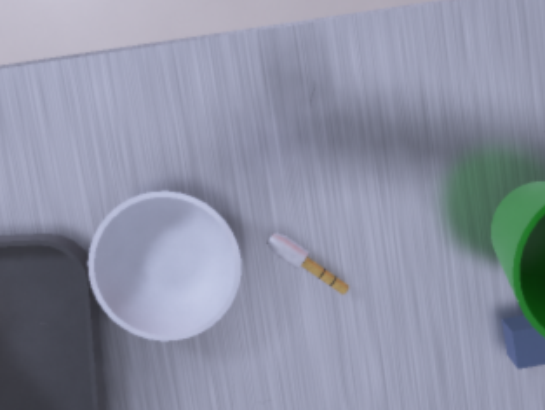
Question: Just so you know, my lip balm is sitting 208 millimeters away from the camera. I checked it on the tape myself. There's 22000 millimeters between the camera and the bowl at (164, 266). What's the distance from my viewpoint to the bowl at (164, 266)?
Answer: About 441 millimeters, going by the photo. Is 22000 millimeters a typo?

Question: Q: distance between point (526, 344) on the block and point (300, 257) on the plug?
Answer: 130 millimeters

